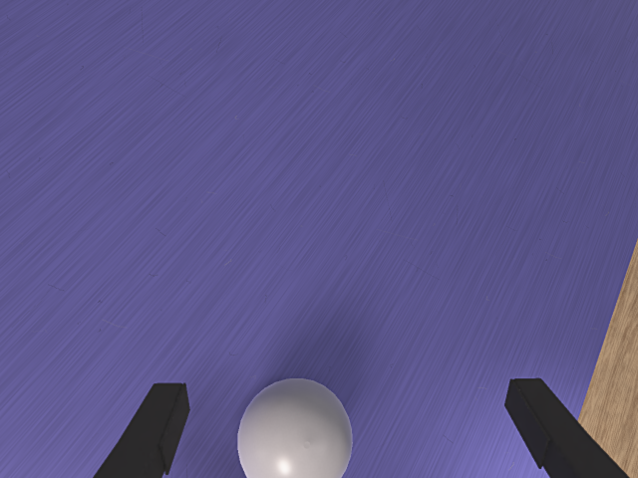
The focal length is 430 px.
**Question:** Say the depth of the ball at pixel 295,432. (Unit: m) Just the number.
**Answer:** 0.188

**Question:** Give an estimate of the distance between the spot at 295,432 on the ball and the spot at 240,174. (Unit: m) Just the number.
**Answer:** 0.165

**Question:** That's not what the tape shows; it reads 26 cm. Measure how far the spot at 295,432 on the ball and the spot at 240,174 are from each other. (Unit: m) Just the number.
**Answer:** 0.26

